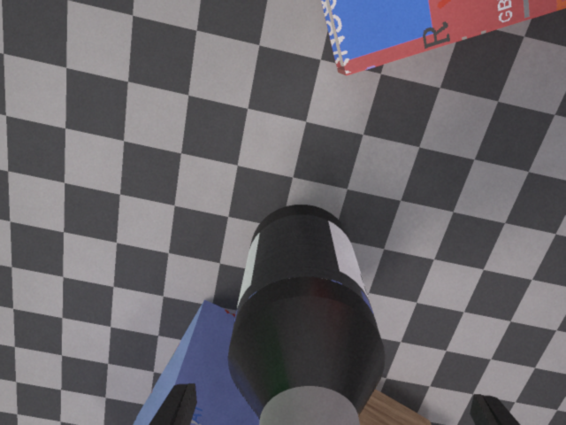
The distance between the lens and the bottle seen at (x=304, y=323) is 12.9 cm.
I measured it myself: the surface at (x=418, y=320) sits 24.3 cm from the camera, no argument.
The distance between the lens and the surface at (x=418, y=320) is 24.3 cm.
